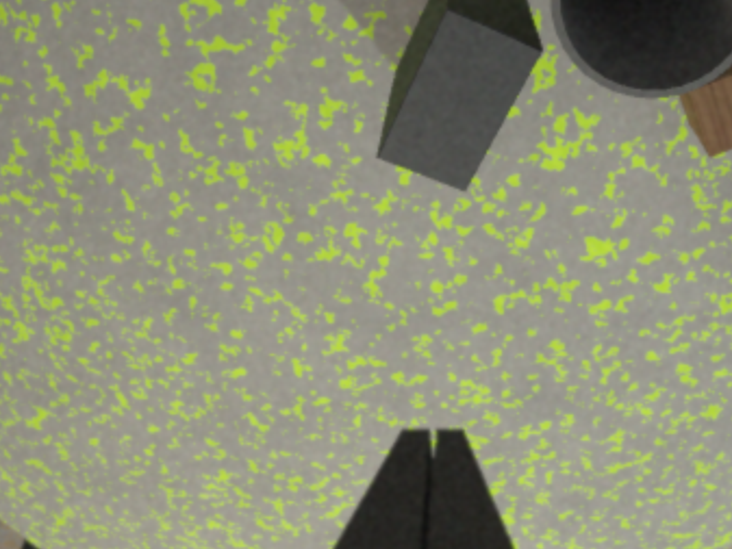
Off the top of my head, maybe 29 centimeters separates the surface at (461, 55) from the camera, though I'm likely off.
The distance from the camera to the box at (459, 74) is 23.6 centimeters.
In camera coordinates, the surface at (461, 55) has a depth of 23.1 centimeters.
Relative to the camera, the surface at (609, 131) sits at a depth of 33.7 centimeters.
